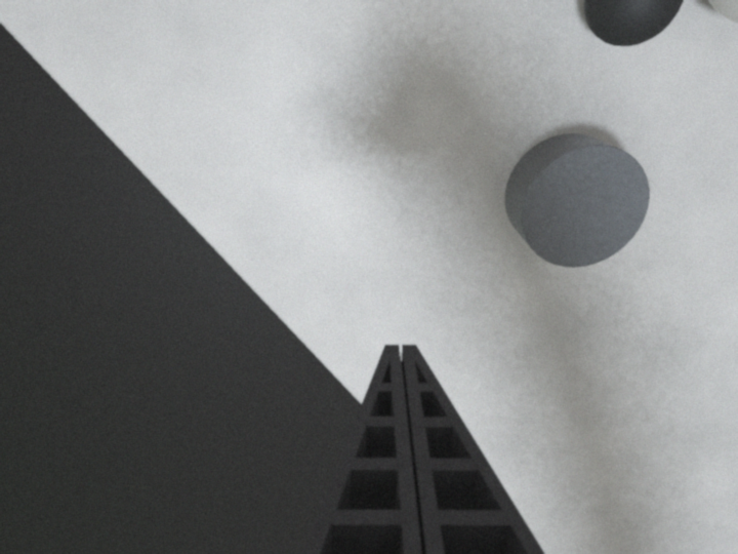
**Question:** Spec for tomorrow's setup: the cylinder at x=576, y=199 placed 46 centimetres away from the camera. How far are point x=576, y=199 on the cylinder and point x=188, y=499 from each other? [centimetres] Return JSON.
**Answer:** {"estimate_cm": 158.3}

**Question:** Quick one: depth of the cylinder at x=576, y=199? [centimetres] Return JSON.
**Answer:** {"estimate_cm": 24.6}

